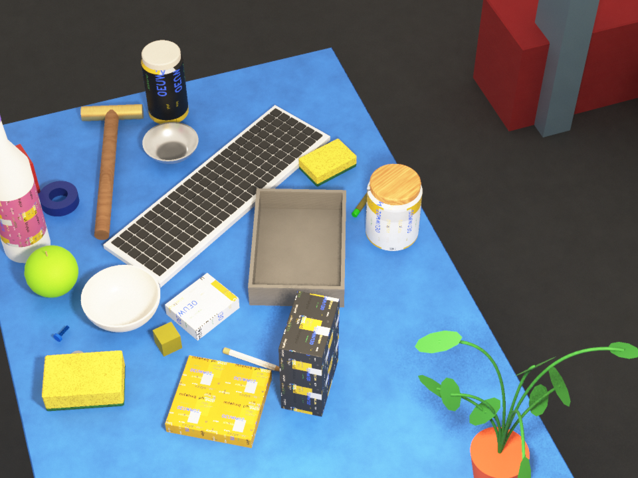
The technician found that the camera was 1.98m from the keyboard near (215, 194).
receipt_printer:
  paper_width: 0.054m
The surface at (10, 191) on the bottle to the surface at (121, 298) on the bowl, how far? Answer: About 0.24m
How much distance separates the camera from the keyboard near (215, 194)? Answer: 1.98m
